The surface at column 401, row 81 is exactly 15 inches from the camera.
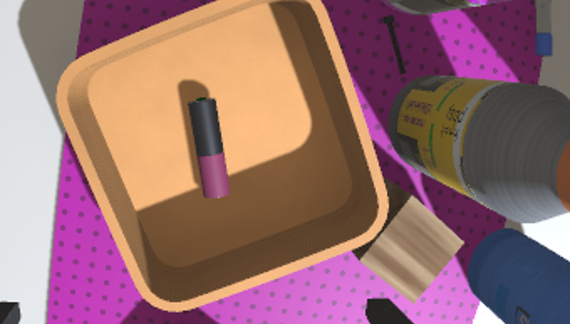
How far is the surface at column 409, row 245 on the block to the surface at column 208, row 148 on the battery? 5.8 inches
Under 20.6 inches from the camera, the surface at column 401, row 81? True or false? true
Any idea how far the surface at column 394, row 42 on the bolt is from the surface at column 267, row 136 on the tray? It comes to 4.4 inches.
